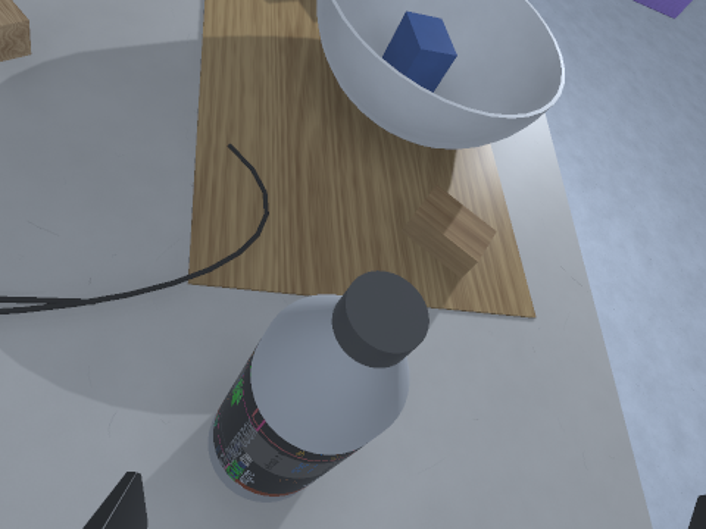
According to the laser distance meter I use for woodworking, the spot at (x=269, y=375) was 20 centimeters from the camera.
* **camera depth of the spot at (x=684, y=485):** 109.8 centimeters
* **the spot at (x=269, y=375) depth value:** 20 centimeters
